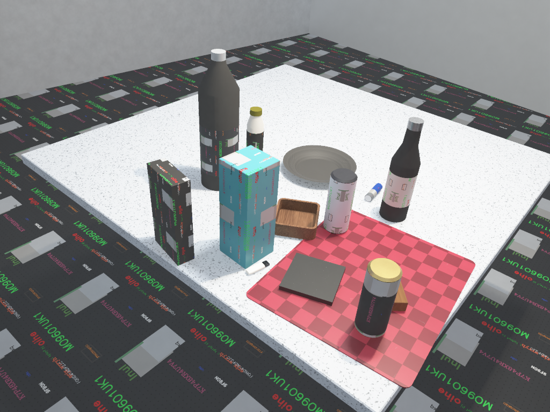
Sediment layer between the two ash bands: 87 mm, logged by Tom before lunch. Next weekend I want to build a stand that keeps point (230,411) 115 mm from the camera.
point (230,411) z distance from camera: 1461 mm
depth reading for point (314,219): 1023 mm
